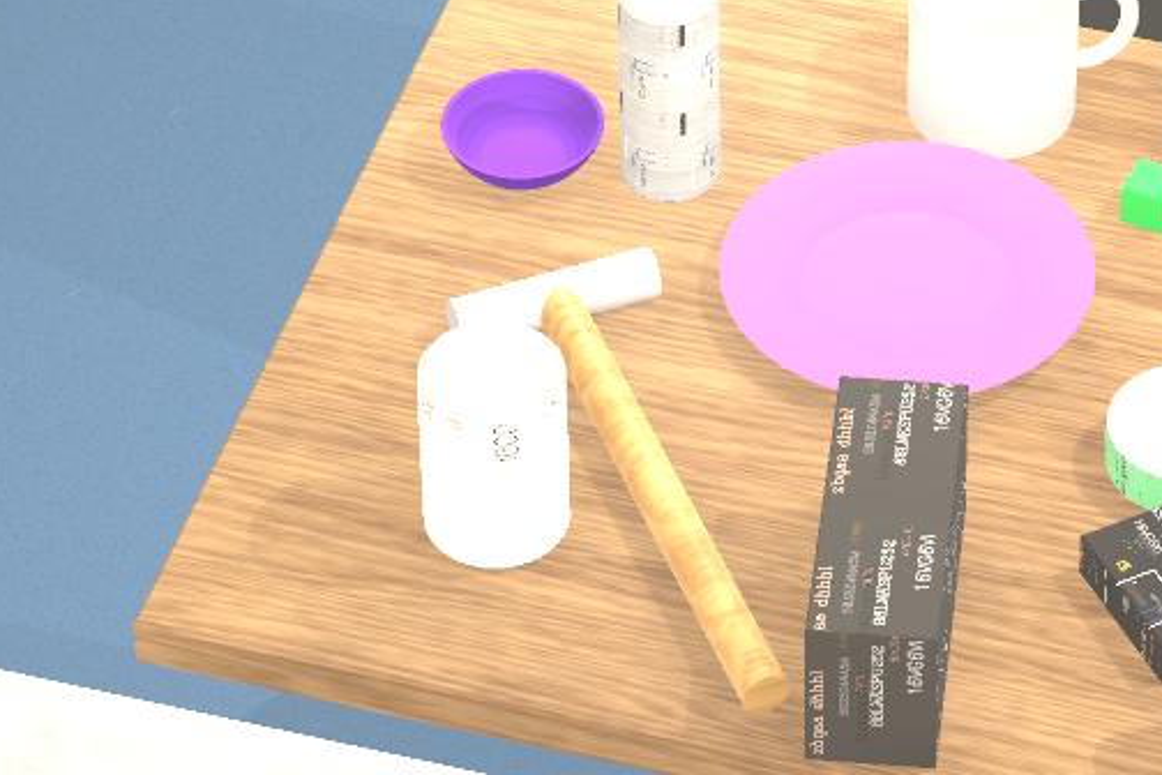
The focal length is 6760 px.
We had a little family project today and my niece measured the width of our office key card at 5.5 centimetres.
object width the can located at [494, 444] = 7 centimetres
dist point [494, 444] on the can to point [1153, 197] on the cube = 43 centimetres
